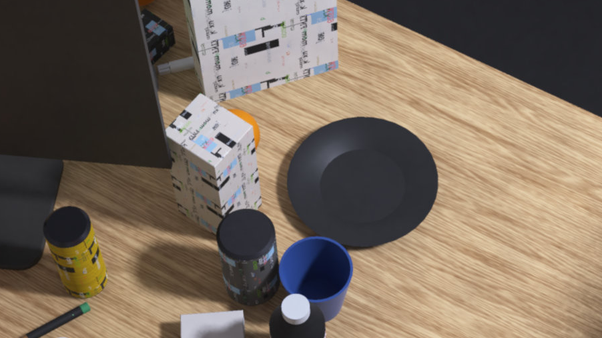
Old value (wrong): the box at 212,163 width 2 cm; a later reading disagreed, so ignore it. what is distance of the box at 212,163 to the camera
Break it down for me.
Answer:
Physical size ≈ 9.7 cm
Edges: (171, 168), (255, 158)
Size in the image = sqrt((255 - 171)^2 + (168 - 158)^2) = 85 px
Focal length ≈ 1460 px
Depth = focal length * physical size / size in the image = 1460 * 9.7 / 85 = 166.6 cm
